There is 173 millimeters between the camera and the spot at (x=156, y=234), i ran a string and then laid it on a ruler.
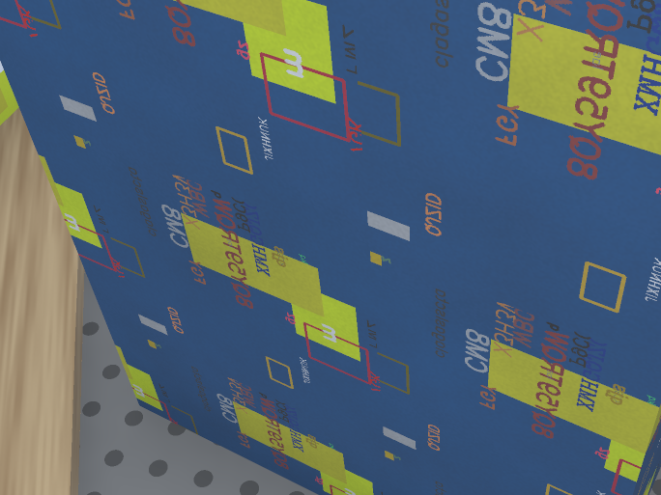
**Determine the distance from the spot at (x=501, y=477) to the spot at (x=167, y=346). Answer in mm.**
I get 73 millimeters.

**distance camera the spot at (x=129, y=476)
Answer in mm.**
The depth is 222 millimeters.

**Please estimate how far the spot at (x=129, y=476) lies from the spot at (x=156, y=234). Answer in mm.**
73 millimeters

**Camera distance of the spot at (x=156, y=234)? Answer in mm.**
That's 173 millimeters.

